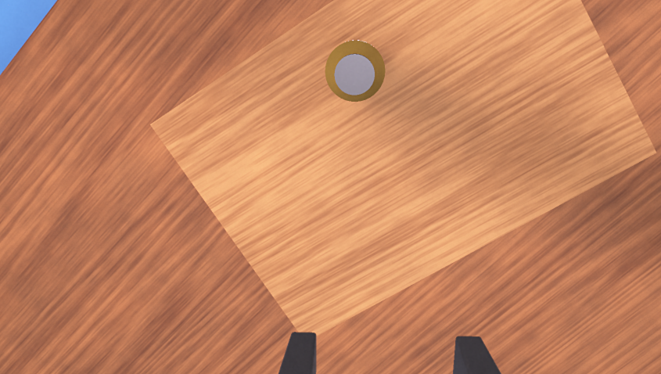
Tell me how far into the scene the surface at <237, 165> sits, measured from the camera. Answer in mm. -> Approx. 562 mm.
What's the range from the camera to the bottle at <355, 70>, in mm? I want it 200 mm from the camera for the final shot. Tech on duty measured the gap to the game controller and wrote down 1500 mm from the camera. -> Approx. 393 mm.
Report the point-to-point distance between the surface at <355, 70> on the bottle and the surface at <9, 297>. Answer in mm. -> Approx. 506 mm.
